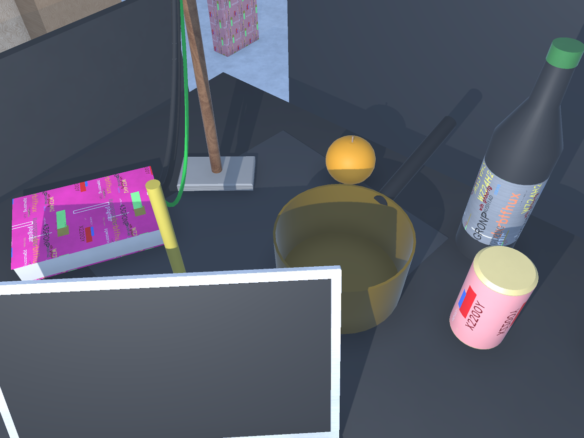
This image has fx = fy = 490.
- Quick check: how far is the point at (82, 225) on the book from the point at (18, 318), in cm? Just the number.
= 26.9
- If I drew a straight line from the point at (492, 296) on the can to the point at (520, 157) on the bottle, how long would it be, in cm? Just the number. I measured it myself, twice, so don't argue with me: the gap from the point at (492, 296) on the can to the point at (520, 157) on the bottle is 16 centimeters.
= 16
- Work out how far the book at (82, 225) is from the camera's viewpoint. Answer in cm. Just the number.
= 69.5
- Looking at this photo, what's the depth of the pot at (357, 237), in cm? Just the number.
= 71.3
